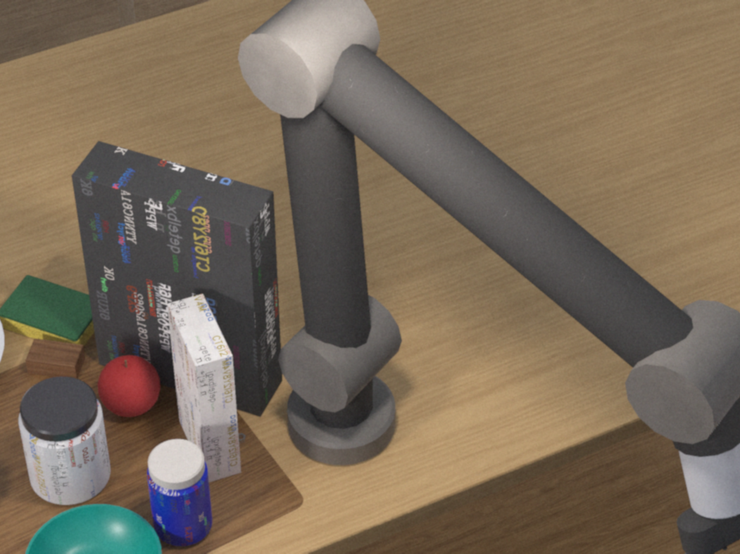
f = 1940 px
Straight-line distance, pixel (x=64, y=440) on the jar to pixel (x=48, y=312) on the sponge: 0.27 metres.
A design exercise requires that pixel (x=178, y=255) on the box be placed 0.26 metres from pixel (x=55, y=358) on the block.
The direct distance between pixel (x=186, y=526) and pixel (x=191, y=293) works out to 0.24 metres.
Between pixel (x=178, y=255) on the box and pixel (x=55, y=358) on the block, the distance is 0.25 metres.
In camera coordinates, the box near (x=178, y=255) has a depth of 1.99 metres.
